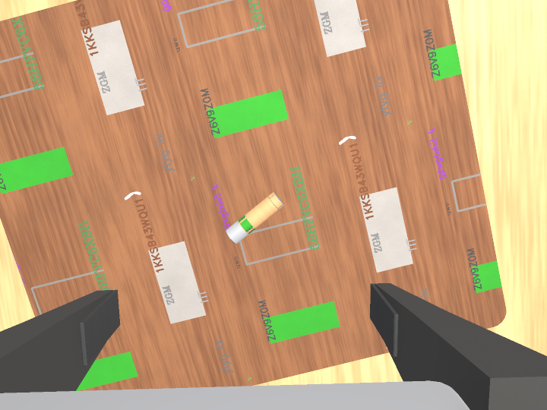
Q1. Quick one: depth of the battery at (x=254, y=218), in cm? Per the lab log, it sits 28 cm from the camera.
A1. 28 cm

